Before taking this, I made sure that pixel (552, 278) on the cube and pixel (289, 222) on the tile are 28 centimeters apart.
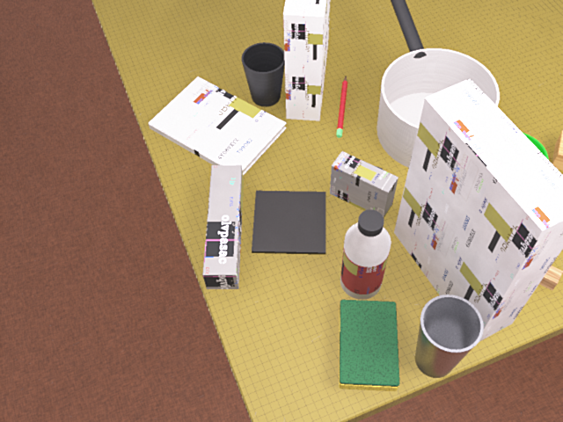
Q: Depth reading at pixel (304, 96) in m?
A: The distance between the lens and pixel (304, 96) is 0.773m.
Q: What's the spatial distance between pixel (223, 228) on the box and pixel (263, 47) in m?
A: The straight-line distance between pixel (223, 228) on the box and pixel (263, 47) is 0.249m.
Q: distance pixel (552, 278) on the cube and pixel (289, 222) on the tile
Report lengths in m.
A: A straight line from pixel (552, 278) on the cube to pixel (289, 222) on the tile would be 0.28m long.
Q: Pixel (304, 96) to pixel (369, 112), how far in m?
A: As the crow flies, pixel (304, 96) to pixel (369, 112) is 0.093m.
